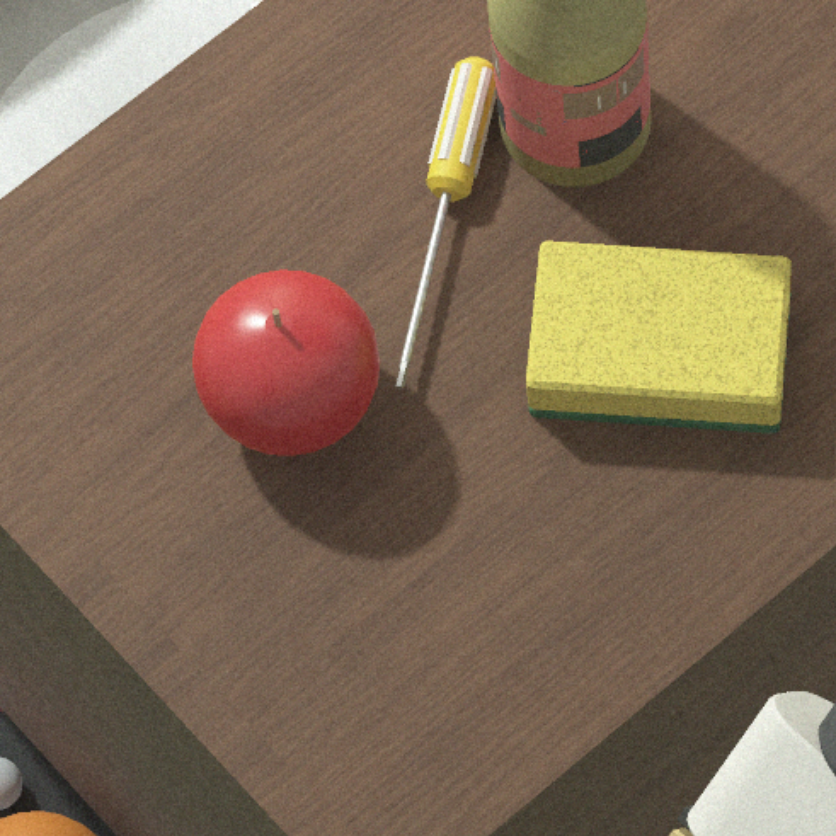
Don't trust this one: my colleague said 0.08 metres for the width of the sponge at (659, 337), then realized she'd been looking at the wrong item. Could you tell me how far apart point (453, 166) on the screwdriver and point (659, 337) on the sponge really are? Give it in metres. 0.11 metres
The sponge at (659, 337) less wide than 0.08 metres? yes
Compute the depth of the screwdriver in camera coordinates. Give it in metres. 1.7 metres
